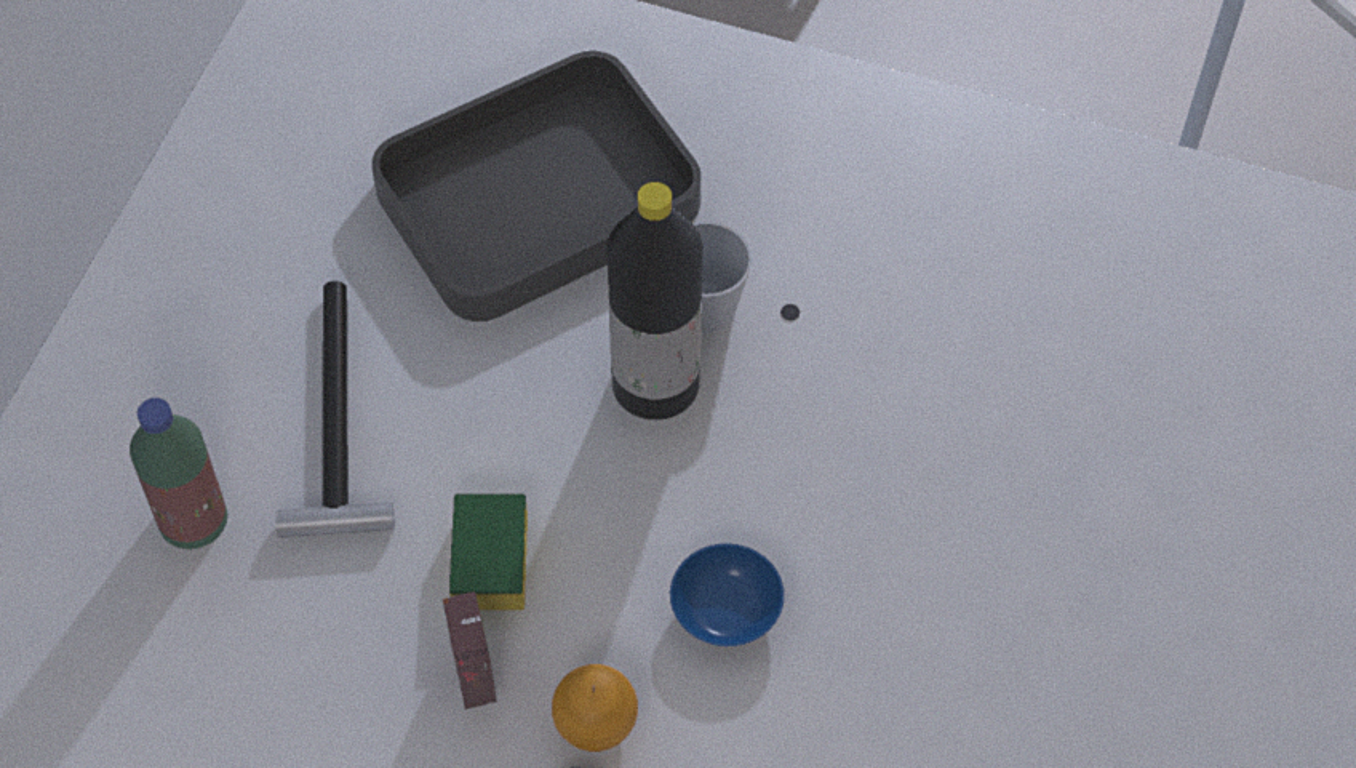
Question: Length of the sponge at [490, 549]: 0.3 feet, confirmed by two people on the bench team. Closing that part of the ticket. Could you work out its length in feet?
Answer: 0.3 feet.

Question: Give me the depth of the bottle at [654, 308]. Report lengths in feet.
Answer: Roughly 5.6 feet.

